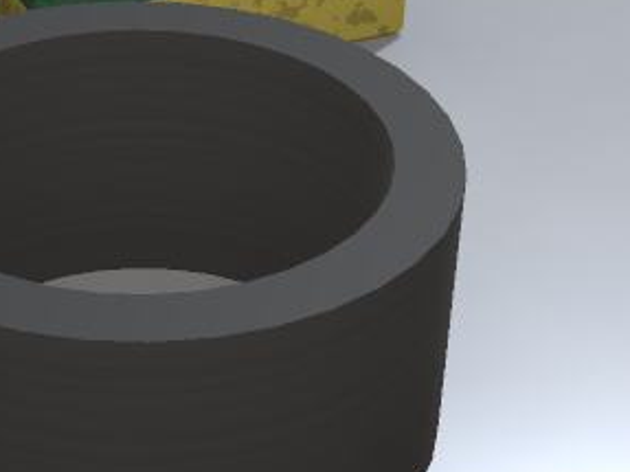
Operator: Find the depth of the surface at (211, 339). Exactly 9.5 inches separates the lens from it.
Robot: 9.5 inches
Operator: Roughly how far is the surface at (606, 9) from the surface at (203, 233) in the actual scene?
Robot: 5.6 inches
